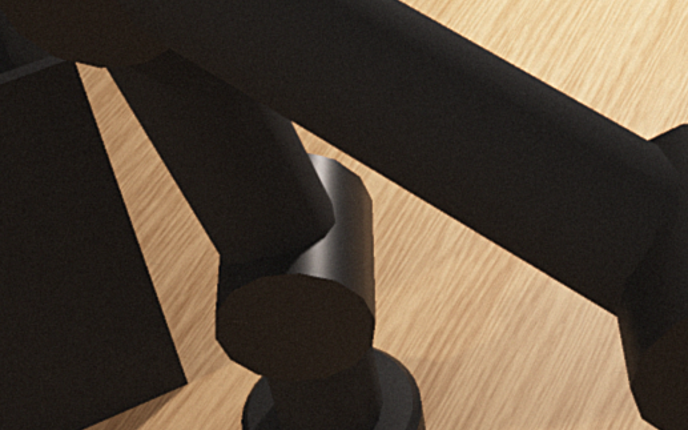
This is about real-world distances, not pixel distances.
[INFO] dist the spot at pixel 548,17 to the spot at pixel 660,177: 55 cm
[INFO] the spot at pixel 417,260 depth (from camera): 80.4 cm
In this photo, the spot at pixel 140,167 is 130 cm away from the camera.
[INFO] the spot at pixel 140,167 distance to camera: 130 cm
